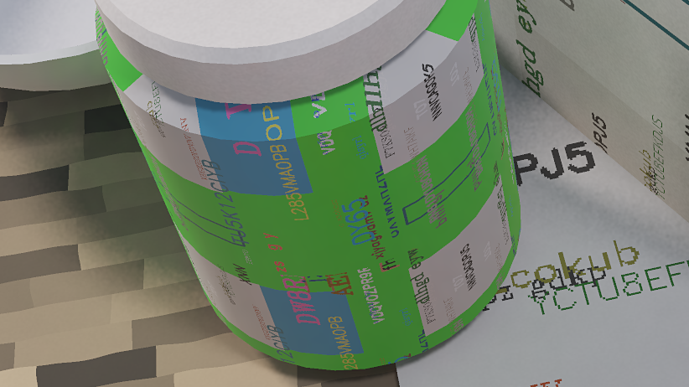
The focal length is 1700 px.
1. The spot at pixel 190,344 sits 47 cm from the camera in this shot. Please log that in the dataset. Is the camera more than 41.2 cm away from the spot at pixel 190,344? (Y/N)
Y
